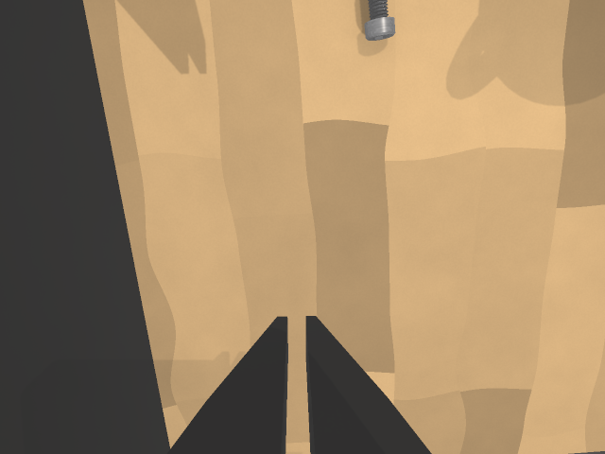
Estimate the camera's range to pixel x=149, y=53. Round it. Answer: It's 0.16m away.
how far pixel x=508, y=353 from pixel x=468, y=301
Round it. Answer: Roughly 0.04m.
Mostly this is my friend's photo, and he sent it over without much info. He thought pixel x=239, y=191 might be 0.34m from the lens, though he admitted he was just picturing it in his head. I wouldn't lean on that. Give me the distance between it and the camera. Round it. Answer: The camera is 0.18m from pixel x=239, y=191.
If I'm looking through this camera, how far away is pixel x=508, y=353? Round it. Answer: 0.21m.
